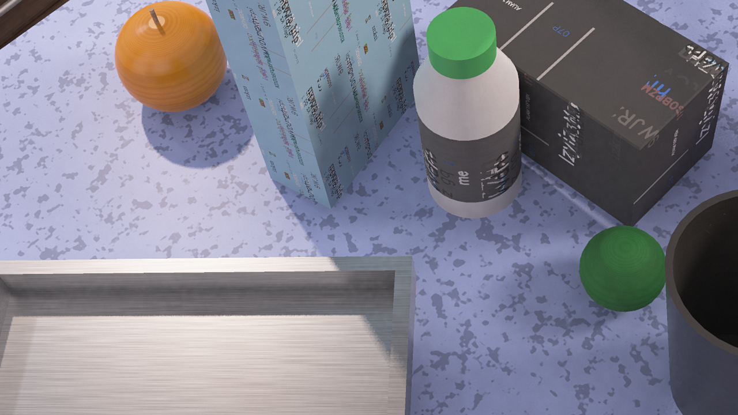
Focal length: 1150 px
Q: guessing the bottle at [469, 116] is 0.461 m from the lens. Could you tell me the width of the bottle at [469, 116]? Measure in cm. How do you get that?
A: Depth: about 52.3 cm
Edges: (418, 119), (519, 105)
Size in the image = sqrt((519 - 418)^2 + (119 - 105)^2) = 102 px
Real size = depth * size in the image / focal length = 52.3 * 102 / 1150 = 4.6 cm
